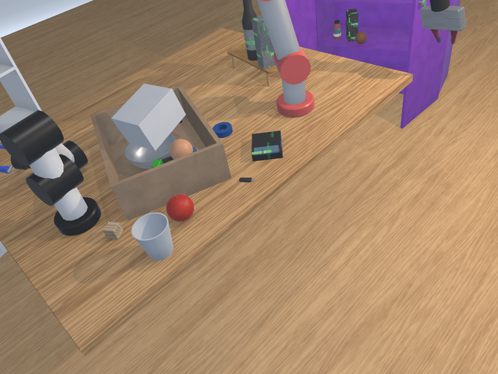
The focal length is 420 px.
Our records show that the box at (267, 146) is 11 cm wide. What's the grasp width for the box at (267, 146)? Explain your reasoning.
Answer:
Actual size ≈ 11.0 cm (as stated)
So the width is 11.0 cm.
